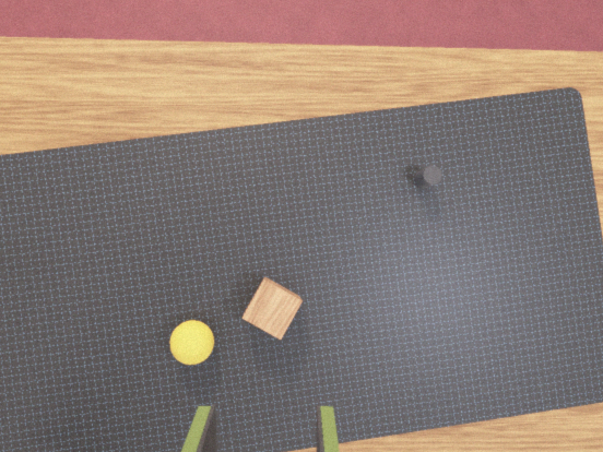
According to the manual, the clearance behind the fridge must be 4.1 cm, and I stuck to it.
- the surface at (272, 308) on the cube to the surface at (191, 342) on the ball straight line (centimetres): 8.3
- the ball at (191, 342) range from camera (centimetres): 41.8
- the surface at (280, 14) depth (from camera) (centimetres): 145
